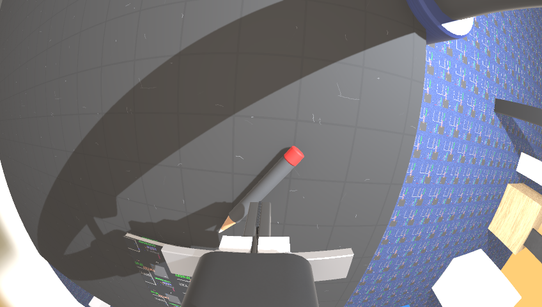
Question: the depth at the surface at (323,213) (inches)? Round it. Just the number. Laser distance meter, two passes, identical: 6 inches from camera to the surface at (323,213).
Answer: 6

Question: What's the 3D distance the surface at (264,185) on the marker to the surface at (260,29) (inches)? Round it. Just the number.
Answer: 4

